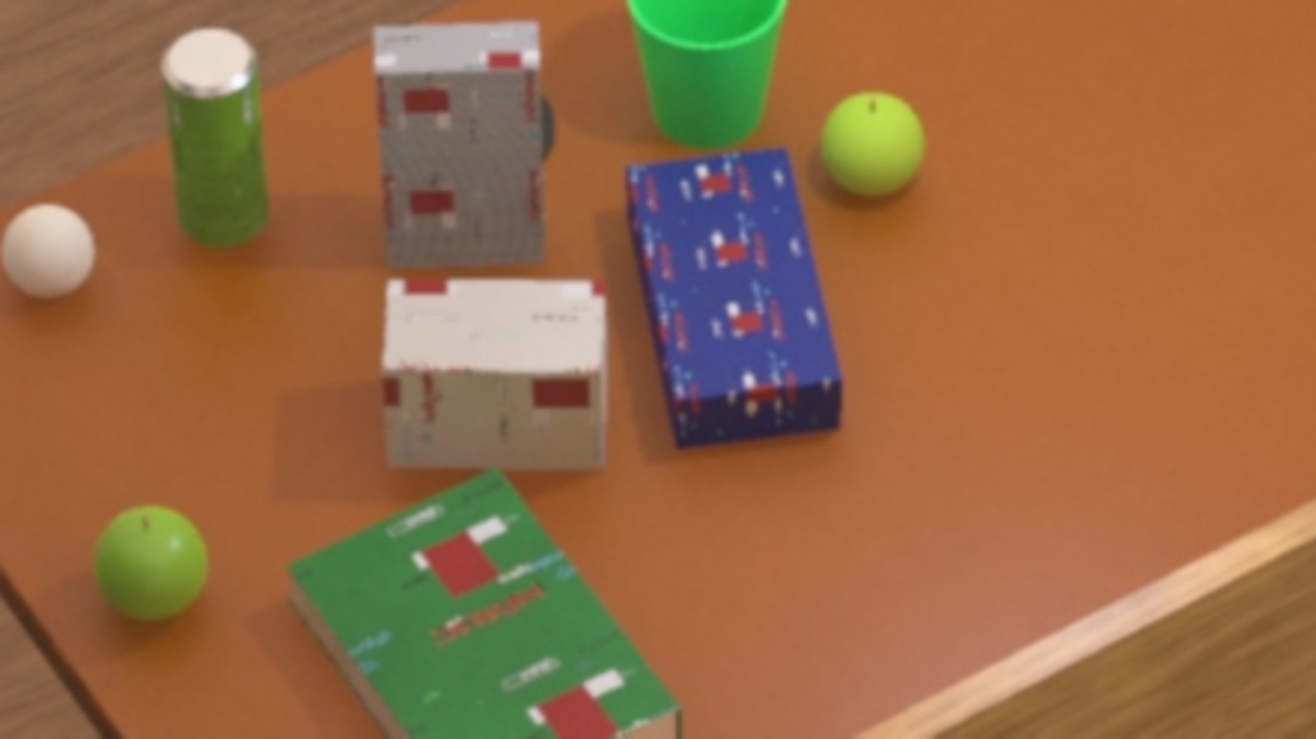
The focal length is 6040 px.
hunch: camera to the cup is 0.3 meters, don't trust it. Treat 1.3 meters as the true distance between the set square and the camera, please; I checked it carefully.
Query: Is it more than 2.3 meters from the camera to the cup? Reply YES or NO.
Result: YES.
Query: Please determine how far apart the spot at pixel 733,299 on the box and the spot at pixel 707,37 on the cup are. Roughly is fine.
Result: About 0.2 meters.
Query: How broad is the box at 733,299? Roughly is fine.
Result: About 0.1 meters.
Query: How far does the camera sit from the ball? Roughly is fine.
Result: About 3.4 meters.
